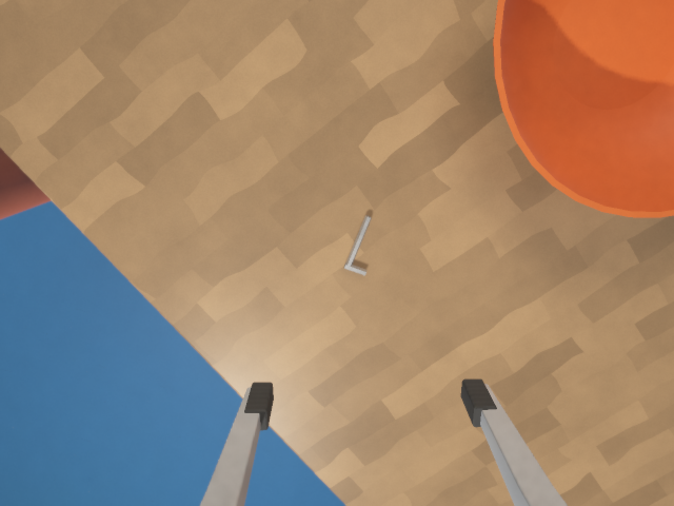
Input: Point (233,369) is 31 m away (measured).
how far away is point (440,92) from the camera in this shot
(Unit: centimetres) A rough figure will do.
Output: Somewhere near 27 cm.
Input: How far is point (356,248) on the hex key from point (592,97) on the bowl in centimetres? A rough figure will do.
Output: approx 16 cm
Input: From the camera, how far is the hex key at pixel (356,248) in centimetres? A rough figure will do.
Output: It's 29 cm away.
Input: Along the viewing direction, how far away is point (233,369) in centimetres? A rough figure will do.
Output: Roughly 31 cm. The 31 m figure must have the wrong number or unit.
